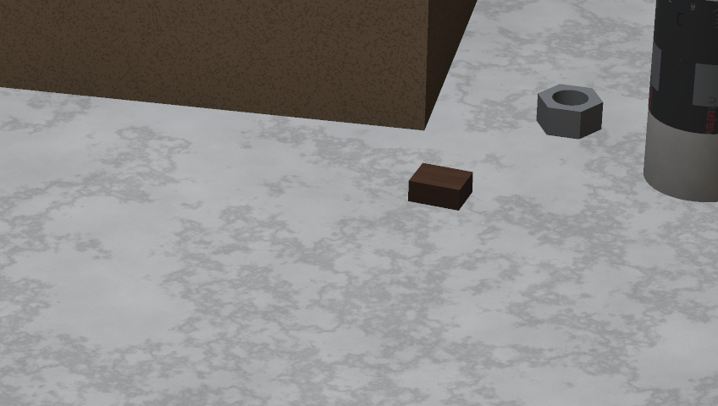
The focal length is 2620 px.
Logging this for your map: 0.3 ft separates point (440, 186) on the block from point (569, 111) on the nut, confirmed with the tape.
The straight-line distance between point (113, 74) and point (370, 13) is 0.4 ft.
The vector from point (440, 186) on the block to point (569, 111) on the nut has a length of 0.3 ft.
